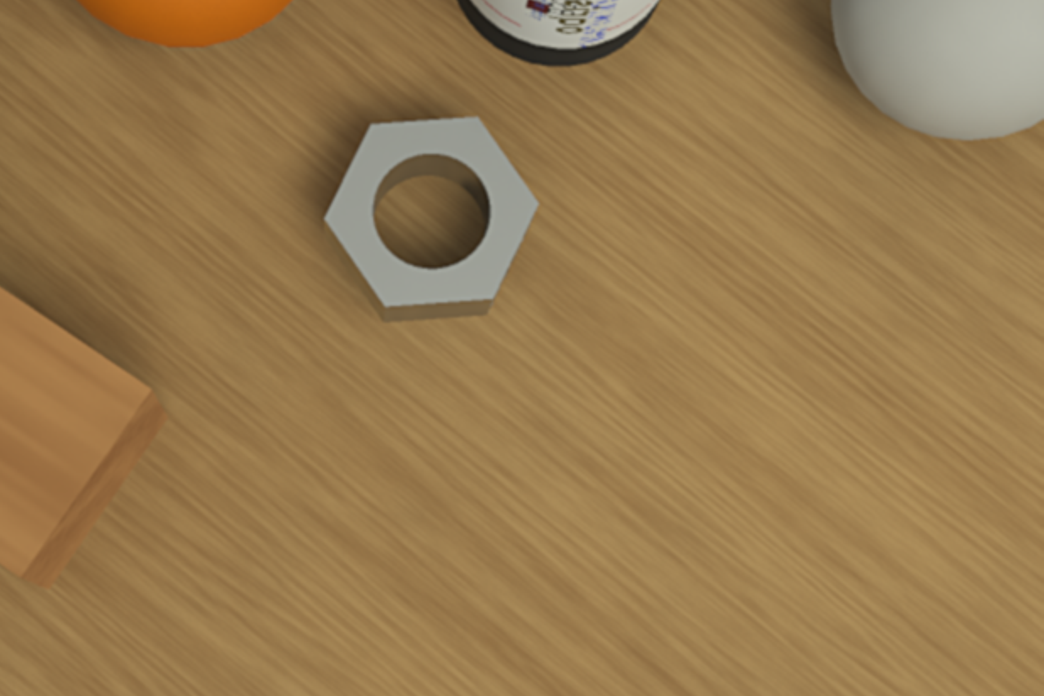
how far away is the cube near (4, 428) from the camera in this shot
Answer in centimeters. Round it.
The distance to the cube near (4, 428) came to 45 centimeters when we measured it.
From what you told me, 45 centimeters.
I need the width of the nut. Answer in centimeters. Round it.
4 centimeters wide.
